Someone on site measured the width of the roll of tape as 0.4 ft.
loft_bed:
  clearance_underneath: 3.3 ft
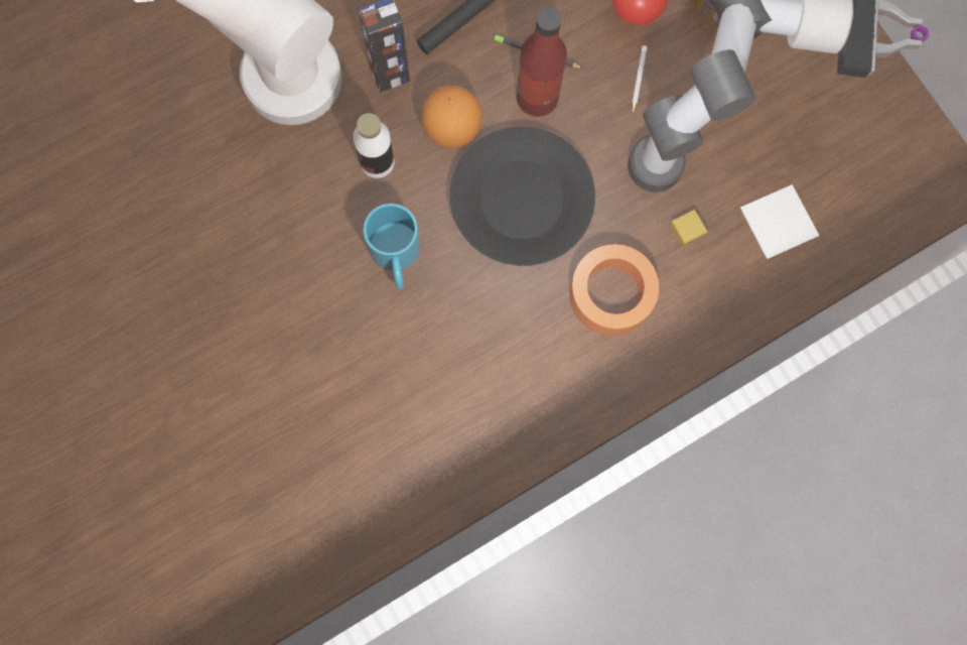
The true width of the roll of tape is 0.4 ft.
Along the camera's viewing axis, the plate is 5.5 ft out.
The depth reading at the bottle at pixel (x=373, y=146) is 5.1 ft.
